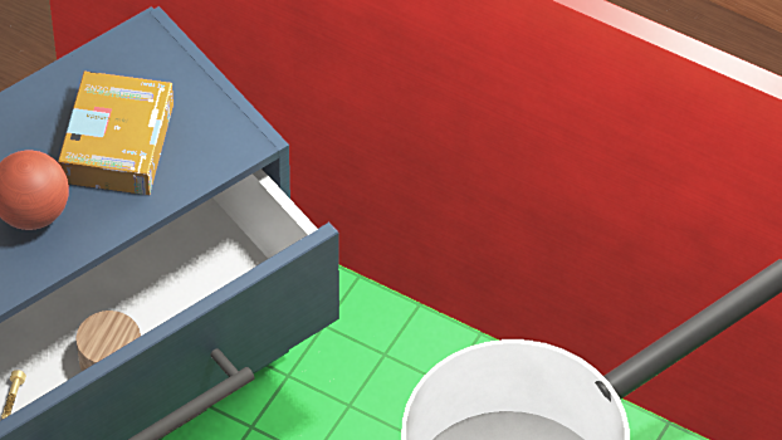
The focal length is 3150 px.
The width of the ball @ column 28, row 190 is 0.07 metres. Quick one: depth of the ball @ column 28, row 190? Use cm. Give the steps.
True size ≈ 7.0 cm (your figure)
Opposite edges: (1, 162), (56, 217)
Apparent size = sqrt((56 - 1)^2 + (217 - 162)^2) = 78 px
Depth = focal length * true size / apparent size = 3150 * 7.0 / 78 = 282.7 cm
